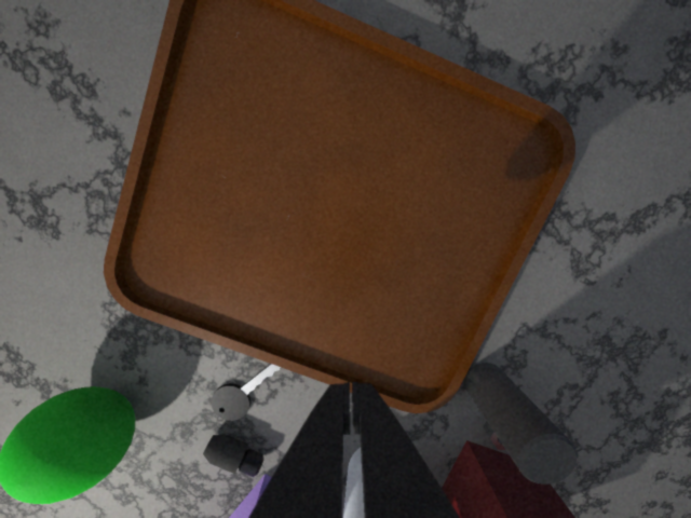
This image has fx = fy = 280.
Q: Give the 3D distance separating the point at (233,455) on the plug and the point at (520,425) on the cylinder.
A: 17.1 centimeters
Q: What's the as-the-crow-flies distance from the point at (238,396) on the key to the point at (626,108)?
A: 29.3 centimeters
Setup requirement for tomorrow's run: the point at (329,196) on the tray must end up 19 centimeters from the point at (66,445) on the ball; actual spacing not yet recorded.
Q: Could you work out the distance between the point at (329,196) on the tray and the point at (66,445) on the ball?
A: 18.9 centimeters
